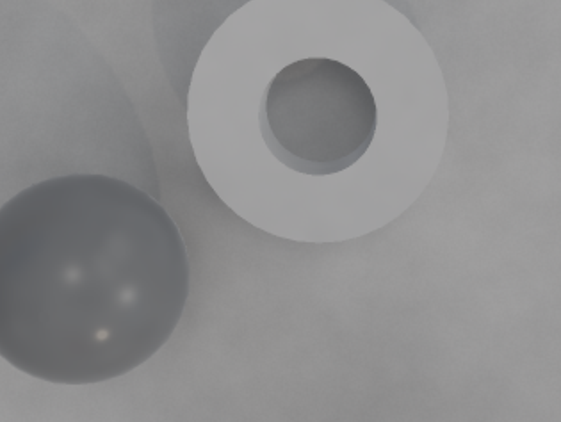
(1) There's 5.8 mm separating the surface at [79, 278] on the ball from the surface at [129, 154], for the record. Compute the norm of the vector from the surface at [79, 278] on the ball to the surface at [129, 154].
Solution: 5.8 mm can't be right. It looks like about 5.8 cm.
